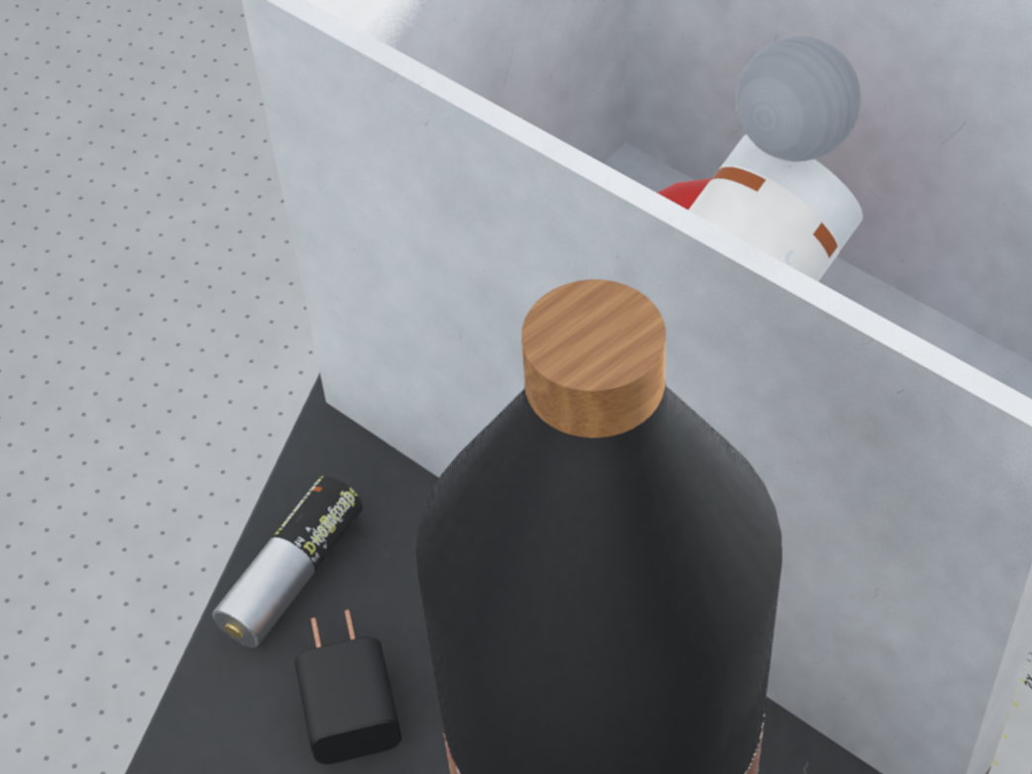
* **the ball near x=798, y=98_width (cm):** 4.2
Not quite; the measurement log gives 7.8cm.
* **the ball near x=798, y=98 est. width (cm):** 7.8
